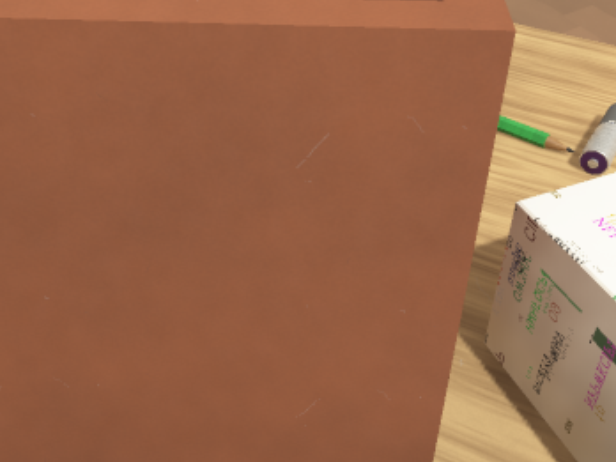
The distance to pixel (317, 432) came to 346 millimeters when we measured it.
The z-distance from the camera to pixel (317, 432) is 346 millimeters.
